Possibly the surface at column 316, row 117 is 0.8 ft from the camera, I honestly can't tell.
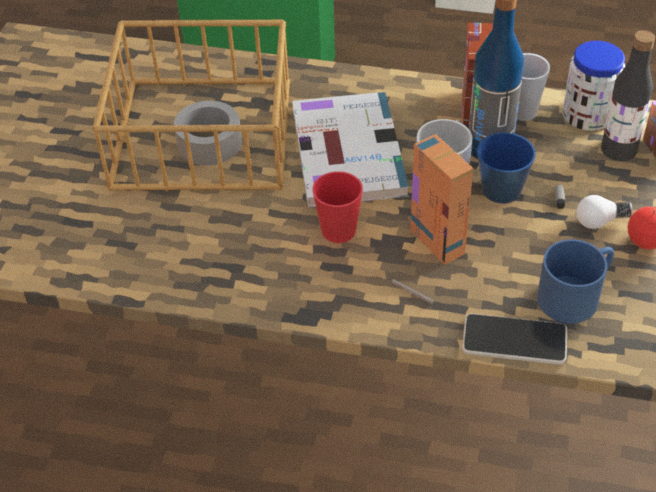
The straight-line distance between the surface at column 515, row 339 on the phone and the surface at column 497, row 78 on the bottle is 1.3 ft.
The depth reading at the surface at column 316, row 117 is 6 ft.
